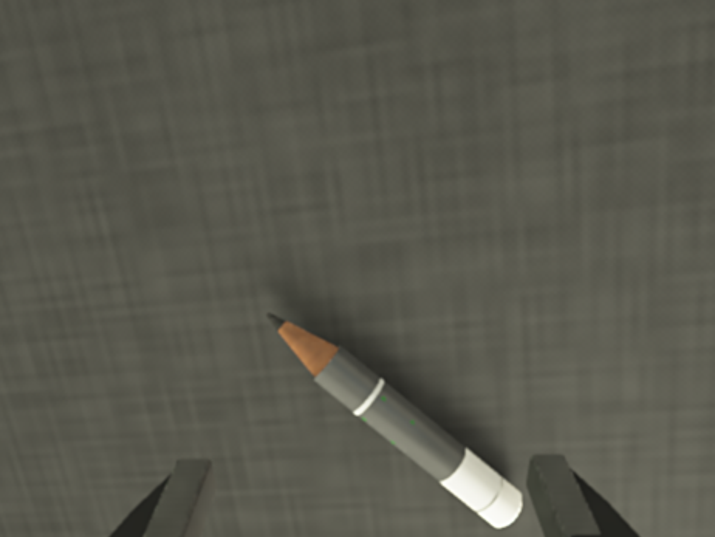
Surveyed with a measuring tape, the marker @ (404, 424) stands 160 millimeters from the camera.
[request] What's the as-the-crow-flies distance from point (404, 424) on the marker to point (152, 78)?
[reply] ~128 millimeters.
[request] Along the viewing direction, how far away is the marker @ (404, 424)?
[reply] 160 millimeters.
